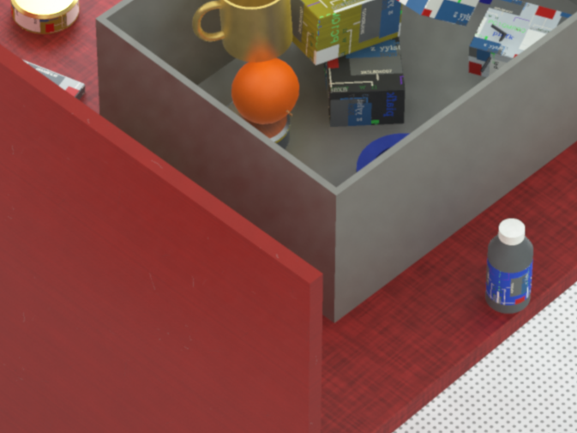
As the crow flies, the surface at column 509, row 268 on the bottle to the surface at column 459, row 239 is 15 cm.
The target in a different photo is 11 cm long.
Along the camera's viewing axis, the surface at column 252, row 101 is 501 cm out.
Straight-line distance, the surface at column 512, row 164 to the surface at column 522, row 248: 19 cm.
